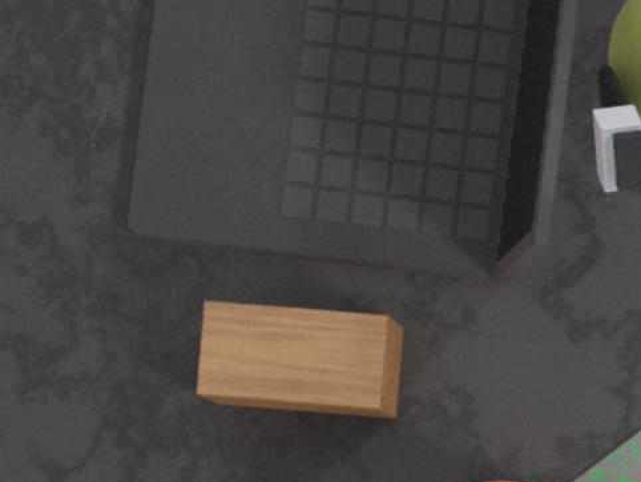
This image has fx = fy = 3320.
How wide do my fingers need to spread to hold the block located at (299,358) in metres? approximately 0.05 m
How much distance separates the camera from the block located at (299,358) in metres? approximately 1.72 m
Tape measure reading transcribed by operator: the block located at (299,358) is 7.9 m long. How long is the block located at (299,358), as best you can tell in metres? I think there's been a mix-up: it looks like 0.1 m, not 7.9 m.
